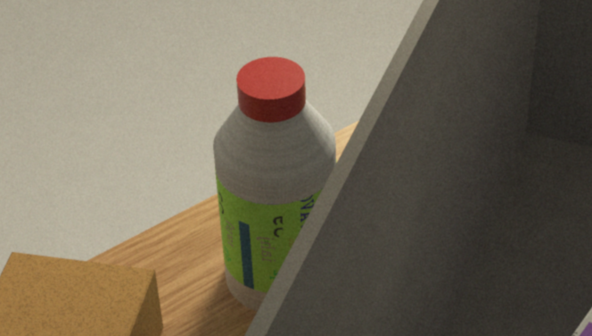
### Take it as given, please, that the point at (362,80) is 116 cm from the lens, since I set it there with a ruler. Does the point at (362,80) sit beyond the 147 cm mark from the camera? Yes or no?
No.

